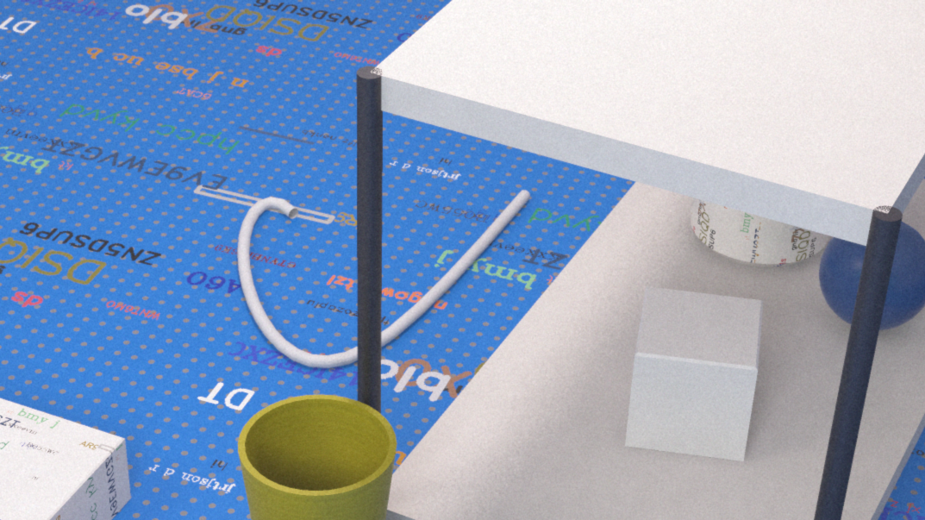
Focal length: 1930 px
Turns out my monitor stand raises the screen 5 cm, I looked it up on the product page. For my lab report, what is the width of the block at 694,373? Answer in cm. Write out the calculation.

Depth ≈ 89.9 cm
Edges: (634, 366), (755, 381)
Size in pixels = √((755 − 634)² + (381 − 366)²) = 122 px
Physical size = depth × size in pixels / focal length = 89.9 × 122 / 1930 = 5.7 cm
